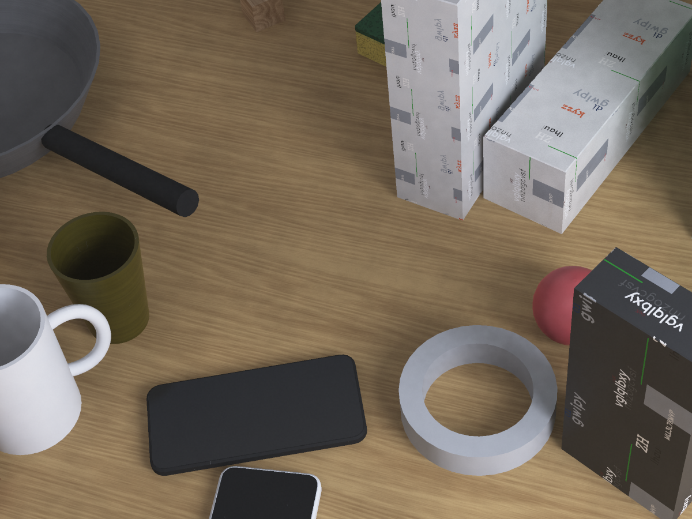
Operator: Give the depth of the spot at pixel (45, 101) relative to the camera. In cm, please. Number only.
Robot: 115.3
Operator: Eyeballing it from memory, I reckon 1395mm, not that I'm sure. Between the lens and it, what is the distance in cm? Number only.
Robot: 115.3
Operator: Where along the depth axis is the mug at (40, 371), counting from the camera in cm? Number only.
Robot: 87.7
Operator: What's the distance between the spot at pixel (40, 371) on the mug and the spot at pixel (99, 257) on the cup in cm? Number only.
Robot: 12.9
